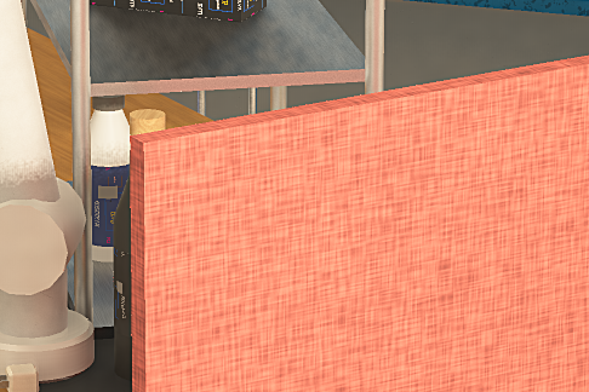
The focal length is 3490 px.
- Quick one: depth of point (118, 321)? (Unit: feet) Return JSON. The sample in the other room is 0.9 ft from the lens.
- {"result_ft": 9.8}
